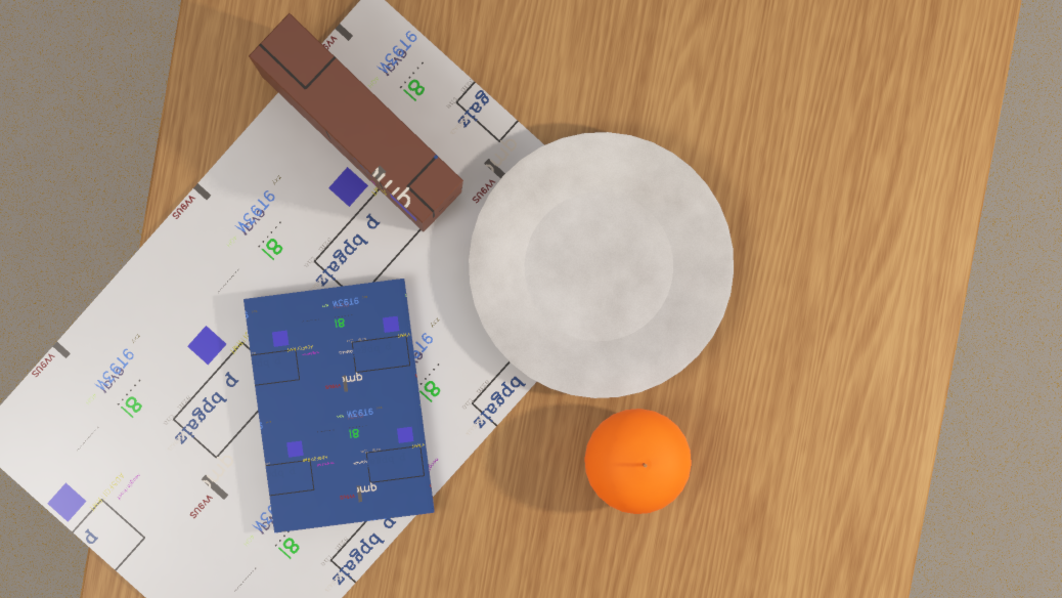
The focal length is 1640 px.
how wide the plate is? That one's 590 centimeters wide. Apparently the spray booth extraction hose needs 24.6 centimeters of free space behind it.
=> It looks closer to 19.8 centimeters, so I'd double-check that 590 centimeters.
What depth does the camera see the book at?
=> 123.6 centimeters.
